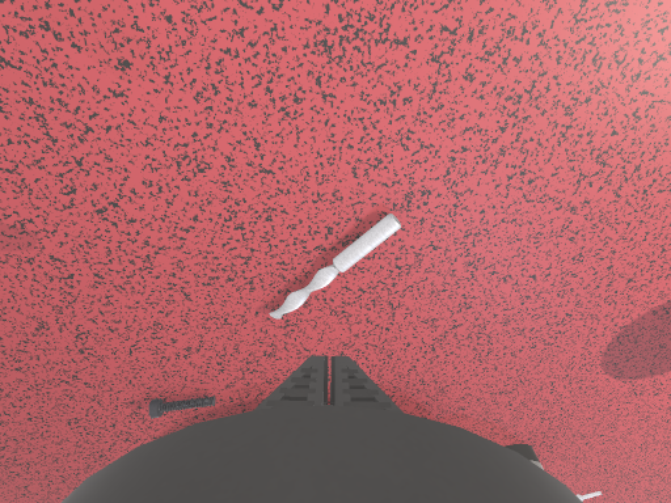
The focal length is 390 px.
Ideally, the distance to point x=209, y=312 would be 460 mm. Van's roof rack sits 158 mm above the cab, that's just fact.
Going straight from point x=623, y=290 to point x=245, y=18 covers 257 mm.
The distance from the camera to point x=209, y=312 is 212 mm.
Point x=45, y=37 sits 129 mm from the camera.
